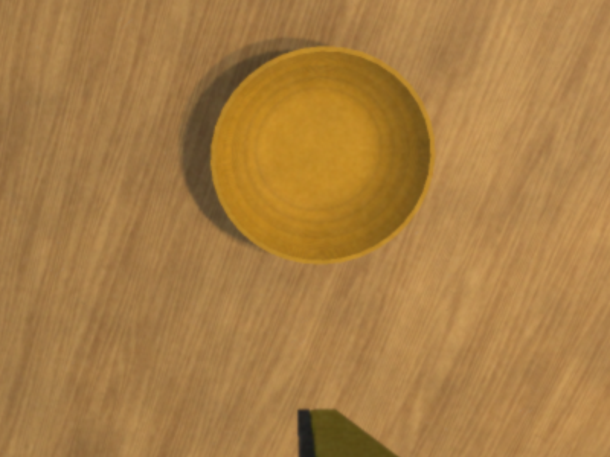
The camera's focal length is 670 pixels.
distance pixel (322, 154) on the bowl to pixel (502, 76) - 13 centimeters
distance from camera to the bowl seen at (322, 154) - 45 centimeters
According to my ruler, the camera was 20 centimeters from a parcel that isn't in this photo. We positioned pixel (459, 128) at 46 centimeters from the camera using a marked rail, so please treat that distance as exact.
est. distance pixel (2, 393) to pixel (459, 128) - 39 centimeters
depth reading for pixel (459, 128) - 46 centimeters
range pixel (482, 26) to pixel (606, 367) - 27 centimeters
